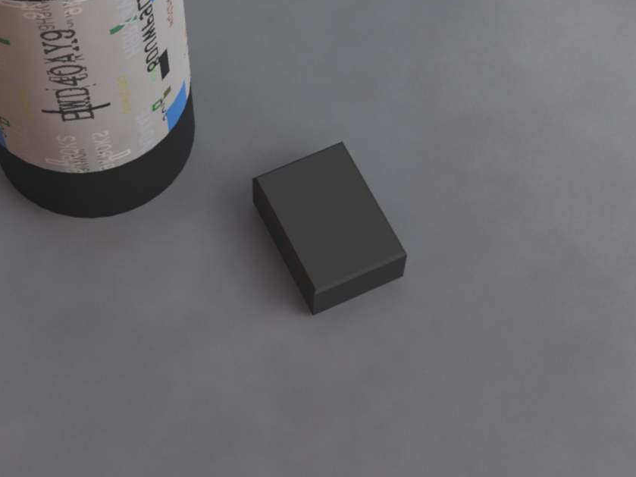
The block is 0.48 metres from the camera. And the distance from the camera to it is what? 0.48 metres
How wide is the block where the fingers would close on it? About 0.038 metres
